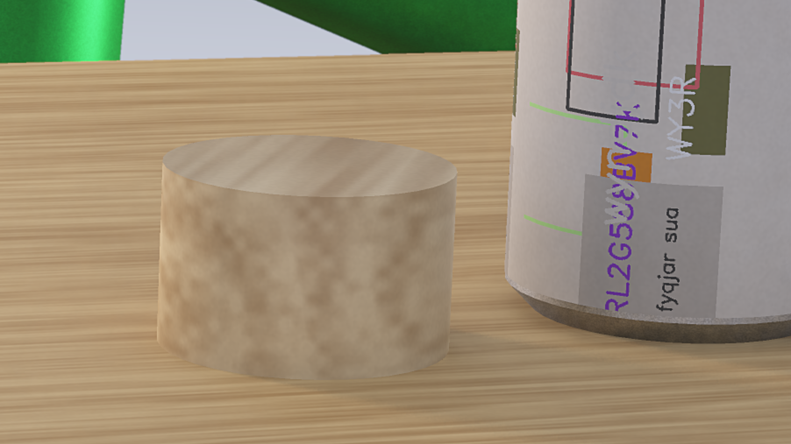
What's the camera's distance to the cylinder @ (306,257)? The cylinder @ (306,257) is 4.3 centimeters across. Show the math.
Actual size ≈ 4.3 cm, as given
Edge pixels: (159, 251), (453, 263)
Apparent size = √((453 − 159)² + (263 − 251)²) = 294 px
Focal length ≈ 4390 px
Distance = focal length × actual size / apparent size = 4390 × 4.3 / 294 = 64.2 cm
